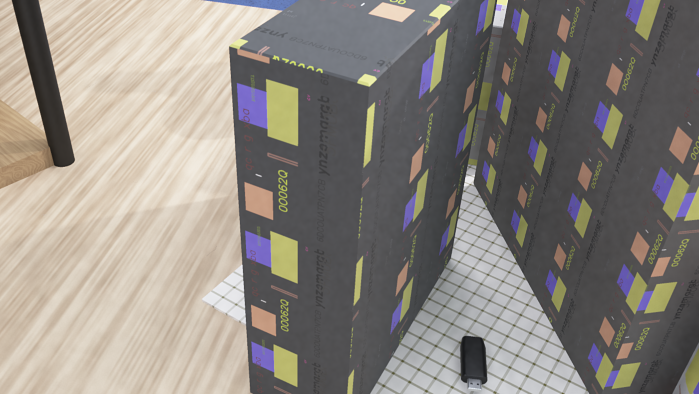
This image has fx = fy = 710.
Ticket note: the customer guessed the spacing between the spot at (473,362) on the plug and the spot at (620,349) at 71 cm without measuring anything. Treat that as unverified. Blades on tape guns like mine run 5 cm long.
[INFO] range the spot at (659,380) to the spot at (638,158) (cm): 14
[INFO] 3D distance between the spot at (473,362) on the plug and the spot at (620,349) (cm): 8
